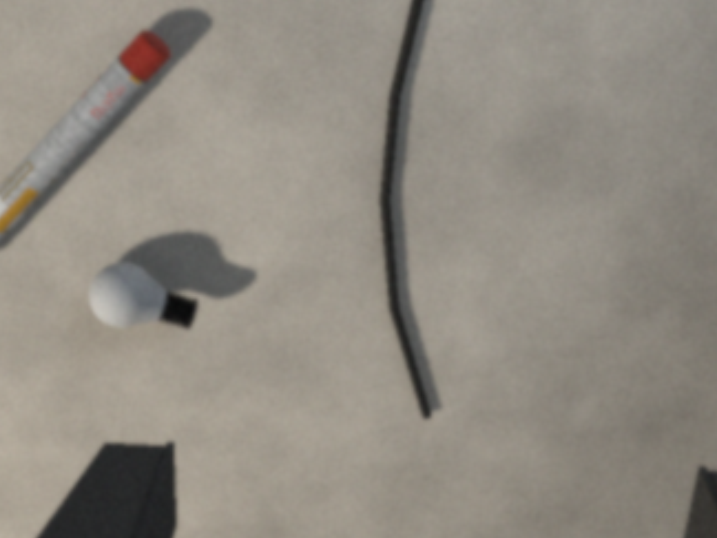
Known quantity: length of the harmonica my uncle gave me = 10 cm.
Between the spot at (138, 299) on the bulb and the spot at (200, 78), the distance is 8 cm.
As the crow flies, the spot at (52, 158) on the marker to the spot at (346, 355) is 14 cm.
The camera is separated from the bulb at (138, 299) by 37 cm.
